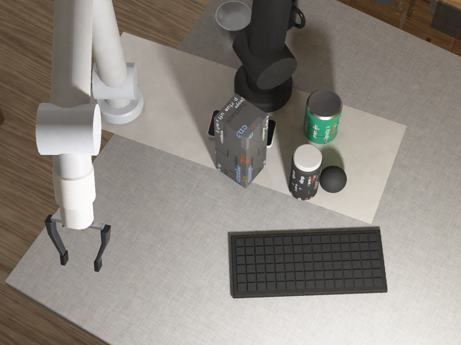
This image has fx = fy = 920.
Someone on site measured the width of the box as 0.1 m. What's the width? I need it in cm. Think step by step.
Physical span = 10.0 cm (your figure)
There's nothing to calculate: the width is 10.0 cm.
